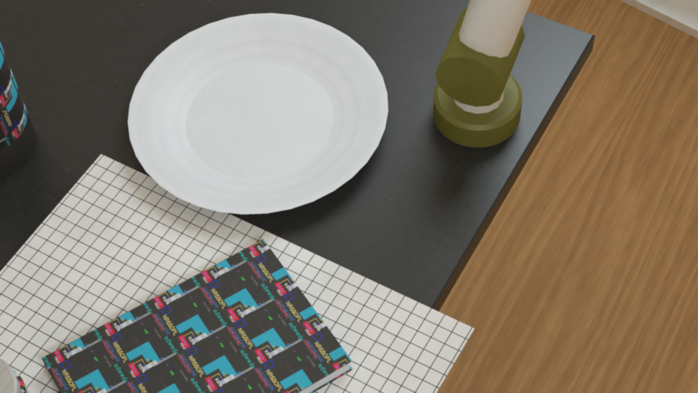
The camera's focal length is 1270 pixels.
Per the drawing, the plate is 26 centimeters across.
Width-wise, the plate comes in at 26 centimeters.
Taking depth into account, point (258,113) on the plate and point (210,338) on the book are 27.1 centimeters apart.
